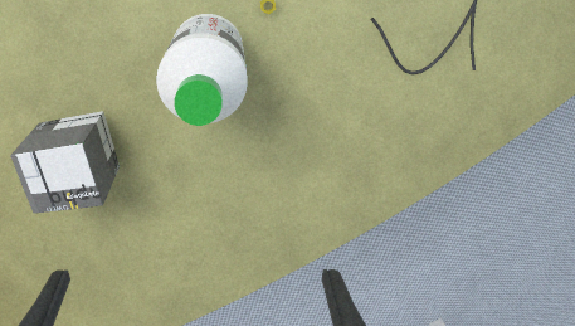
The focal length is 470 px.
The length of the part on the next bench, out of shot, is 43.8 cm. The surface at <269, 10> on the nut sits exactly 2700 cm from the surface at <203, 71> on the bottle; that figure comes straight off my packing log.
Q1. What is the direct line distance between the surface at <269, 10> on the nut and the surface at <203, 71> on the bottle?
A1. It looks closer to 13 cm, so I'd double-check that 2700 cm.

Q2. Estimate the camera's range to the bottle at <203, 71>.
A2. Approximately 29.3 cm.

